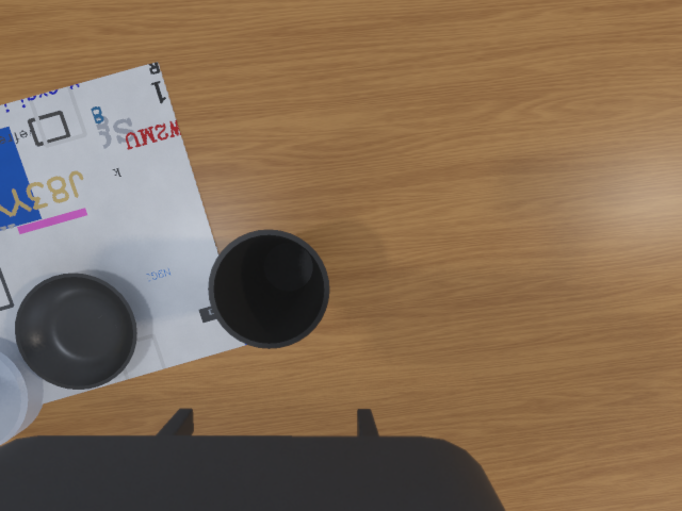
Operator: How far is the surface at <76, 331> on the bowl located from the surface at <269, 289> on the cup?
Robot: Just about 16.3 centimeters.
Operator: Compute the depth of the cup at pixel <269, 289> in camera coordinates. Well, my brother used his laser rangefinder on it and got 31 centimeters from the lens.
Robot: The depth is 31 centimeters.
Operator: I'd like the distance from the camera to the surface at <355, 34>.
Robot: It's 31.3 centimeters away.
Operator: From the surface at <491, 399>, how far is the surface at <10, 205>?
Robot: I get 43 centimeters.
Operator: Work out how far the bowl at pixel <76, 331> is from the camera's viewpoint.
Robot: 31.8 centimeters from the camera.
